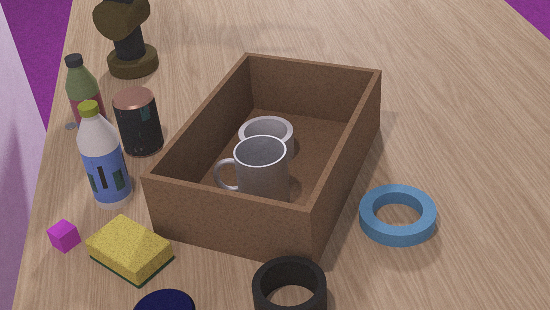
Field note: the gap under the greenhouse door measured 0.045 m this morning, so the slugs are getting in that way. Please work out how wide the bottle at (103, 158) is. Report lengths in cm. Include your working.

Depth ≈ 99.2 cm
Edges: (82, 160), (121, 148)
Apparent size = √((121 − 82)² + (160 − 148)²) = 41 px
Focal length ≈ 630 px
True size = depth × apparent size / focal length = 99.2 × 41 / 630 = 6.5 cm
